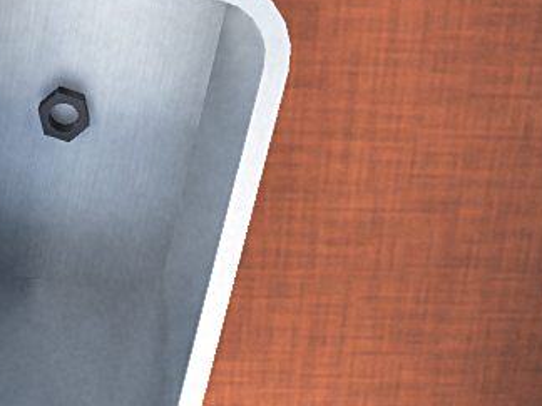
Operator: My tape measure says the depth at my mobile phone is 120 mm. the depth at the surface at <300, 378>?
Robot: About 328 mm
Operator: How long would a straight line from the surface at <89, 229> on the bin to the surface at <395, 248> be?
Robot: About 94 mm
